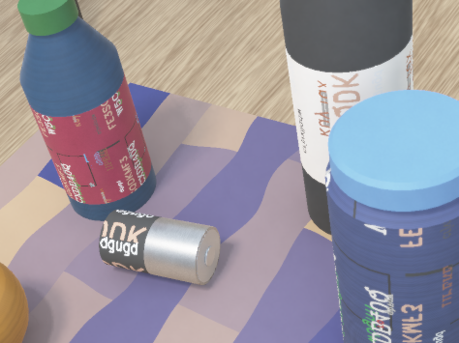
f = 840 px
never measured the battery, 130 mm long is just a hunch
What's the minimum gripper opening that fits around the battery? 32 mm.
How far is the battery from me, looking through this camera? 456 mm.
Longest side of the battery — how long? 67 mm.
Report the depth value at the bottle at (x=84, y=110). 463 mm.
